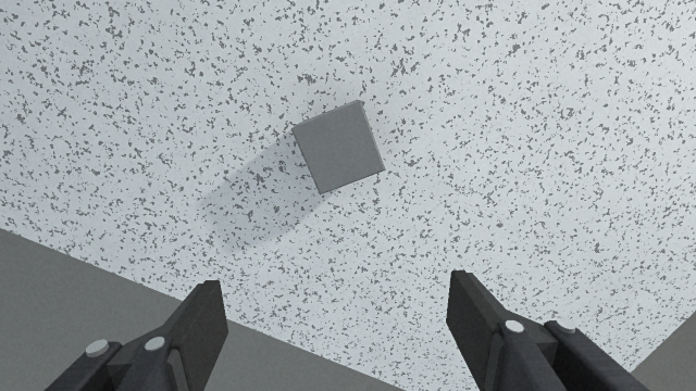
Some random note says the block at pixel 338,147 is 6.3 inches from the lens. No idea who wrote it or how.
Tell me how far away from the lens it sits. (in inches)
7.9 inches.
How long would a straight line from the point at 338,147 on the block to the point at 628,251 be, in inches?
11.5 inches.
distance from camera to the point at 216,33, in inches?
8.7 inches.
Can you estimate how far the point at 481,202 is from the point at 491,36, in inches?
5.1 inches.
